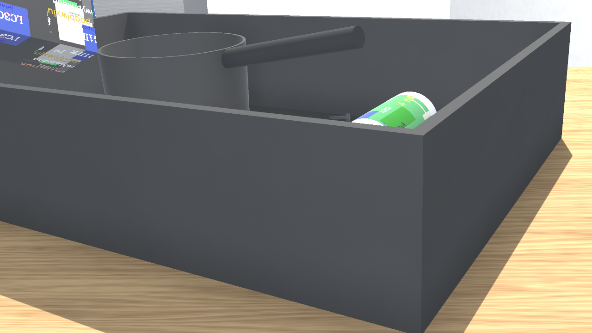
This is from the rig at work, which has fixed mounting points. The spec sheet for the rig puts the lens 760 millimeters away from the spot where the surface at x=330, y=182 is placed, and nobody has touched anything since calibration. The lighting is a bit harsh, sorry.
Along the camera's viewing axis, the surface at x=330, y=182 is 760 millimeters out.
